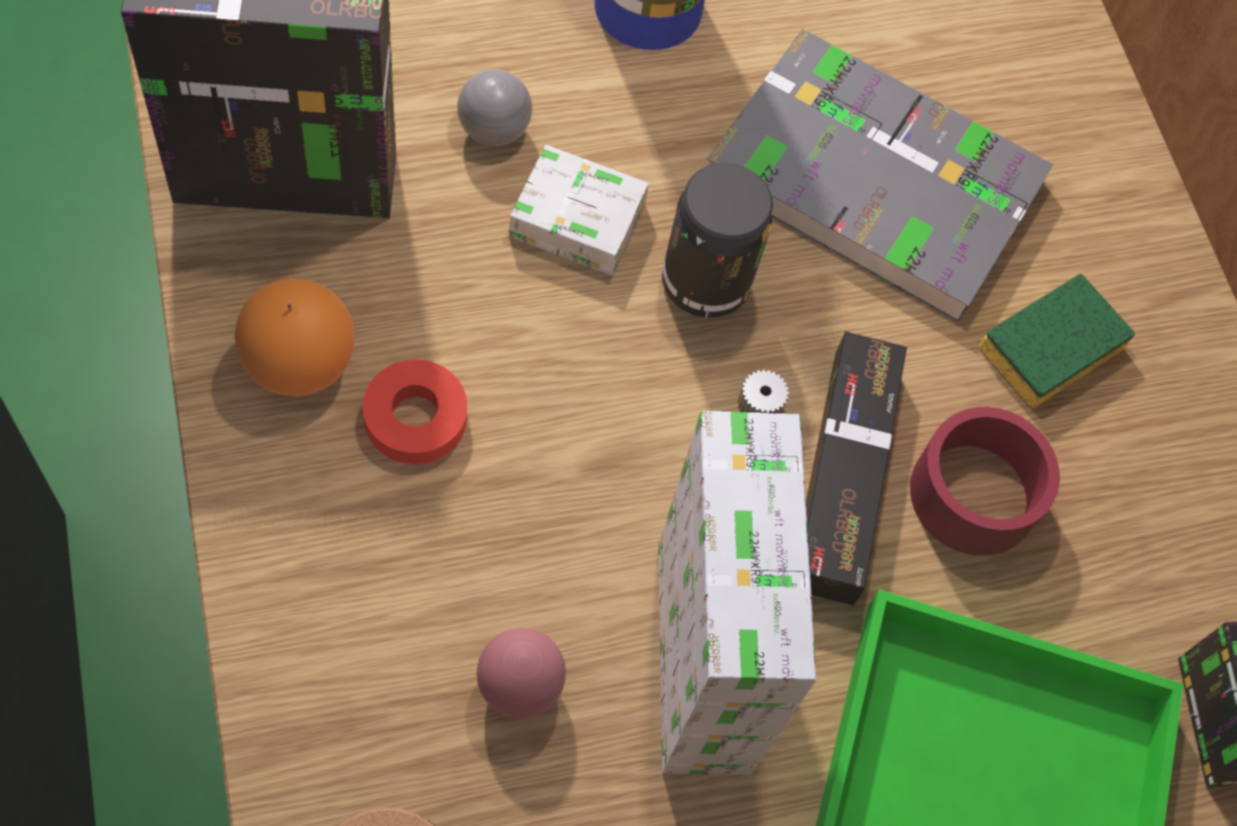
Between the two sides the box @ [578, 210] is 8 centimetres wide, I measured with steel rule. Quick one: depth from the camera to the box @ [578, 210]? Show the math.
Real size ~ 8.0 cm, as given
Edge pixels: (524, 189), (632, 230)
Apparent size = sqrt((632 - 524)**2 + (230 - 189)**2) = 116 px
Focal length ~ 1630 px
Depth = focal length * real size / apparent size = 1630 * 8.0 / 116 = 112.4 cm
